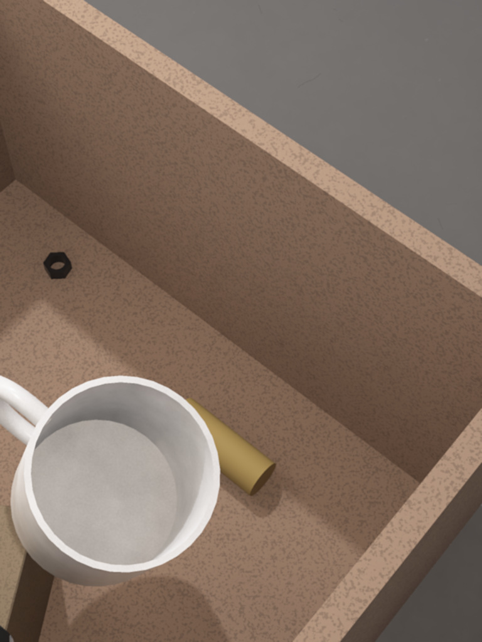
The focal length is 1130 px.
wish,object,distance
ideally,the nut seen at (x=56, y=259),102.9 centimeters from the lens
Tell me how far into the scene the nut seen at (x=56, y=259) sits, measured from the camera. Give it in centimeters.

75.7

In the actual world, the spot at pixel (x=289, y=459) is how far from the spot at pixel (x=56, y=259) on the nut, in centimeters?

21

